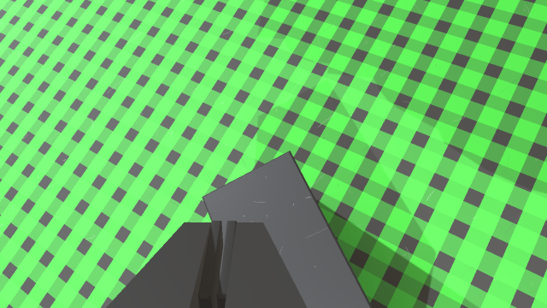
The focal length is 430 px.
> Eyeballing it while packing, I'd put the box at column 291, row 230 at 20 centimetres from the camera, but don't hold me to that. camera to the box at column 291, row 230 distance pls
17.3 centimetres
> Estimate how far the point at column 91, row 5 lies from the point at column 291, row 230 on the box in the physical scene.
29.6 centimetres
